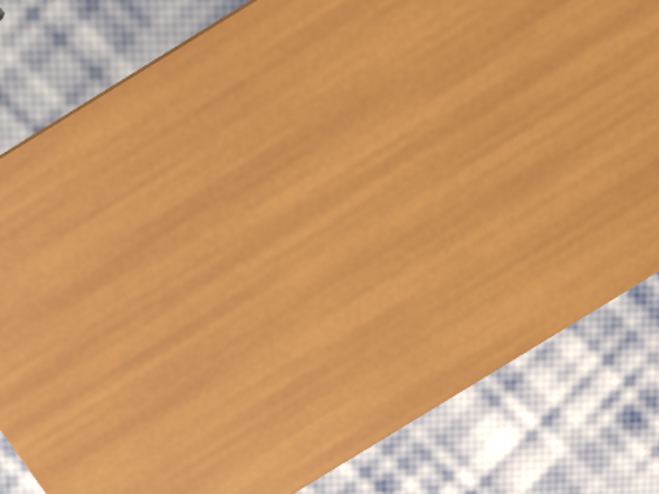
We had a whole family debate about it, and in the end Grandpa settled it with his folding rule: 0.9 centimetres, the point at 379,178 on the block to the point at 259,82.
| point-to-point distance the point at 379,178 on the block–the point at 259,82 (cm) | 0.9 |
